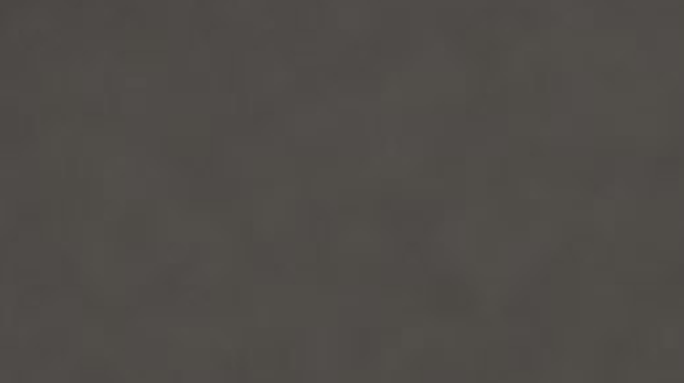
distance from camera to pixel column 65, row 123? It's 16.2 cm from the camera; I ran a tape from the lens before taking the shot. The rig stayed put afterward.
16.2 cm
